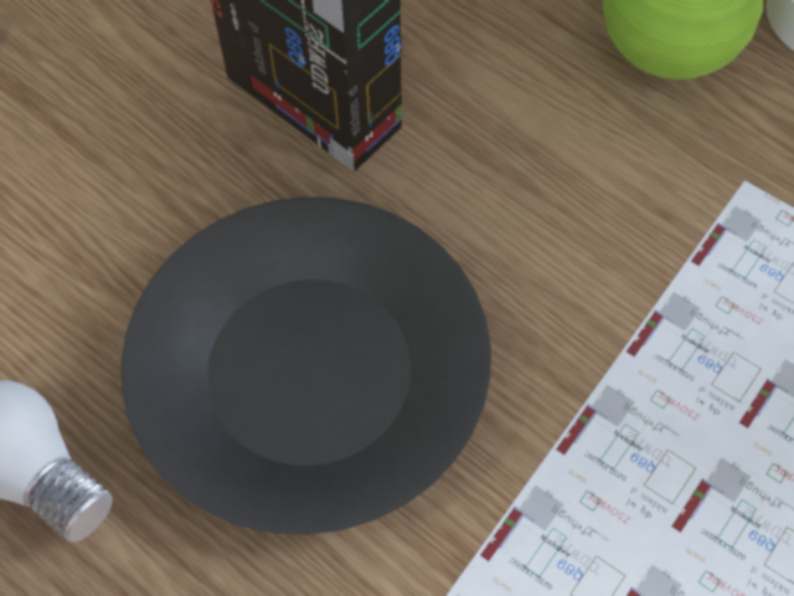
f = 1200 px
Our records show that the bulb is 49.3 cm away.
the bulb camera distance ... 49.3 cm
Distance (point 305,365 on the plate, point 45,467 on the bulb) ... 12.3 cm
